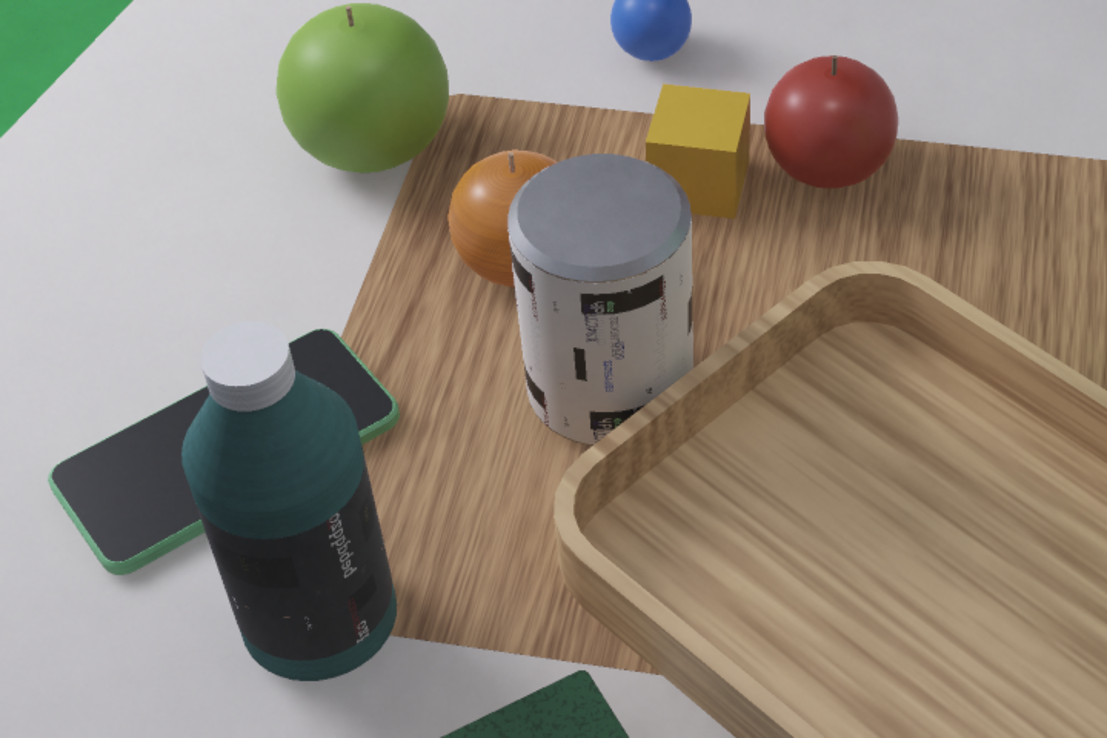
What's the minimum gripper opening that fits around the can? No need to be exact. The width across the can works out to 7 cm.
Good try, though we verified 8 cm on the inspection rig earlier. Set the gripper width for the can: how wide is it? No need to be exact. The width of the can is 8 cm.
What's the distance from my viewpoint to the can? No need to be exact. The distance between the lens and the can is 81 cm.
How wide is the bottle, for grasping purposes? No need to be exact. In reality, the bottle is 7 cm wide.
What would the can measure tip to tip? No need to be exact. The span of the can along its longest direction is 13 cm.
